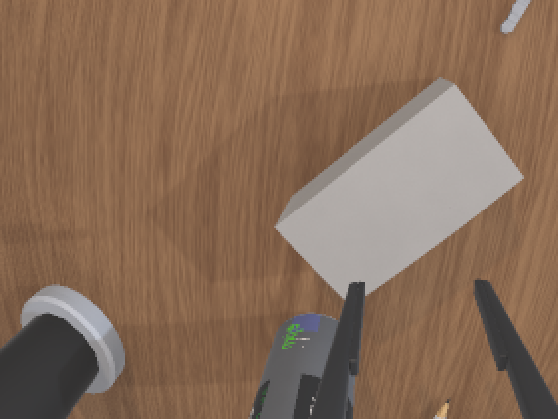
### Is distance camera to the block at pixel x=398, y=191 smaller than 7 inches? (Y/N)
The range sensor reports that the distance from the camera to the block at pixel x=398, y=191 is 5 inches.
Y

